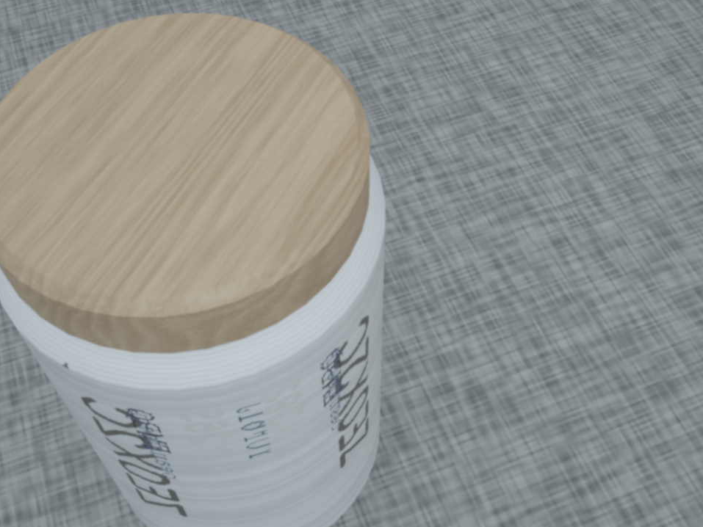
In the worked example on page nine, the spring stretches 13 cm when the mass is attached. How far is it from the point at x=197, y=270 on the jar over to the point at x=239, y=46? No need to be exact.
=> About 5 cm apart.
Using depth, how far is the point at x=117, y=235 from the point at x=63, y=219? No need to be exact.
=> It's about 1 cm.
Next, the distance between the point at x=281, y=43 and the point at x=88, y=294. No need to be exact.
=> They're about 6 cm apart.
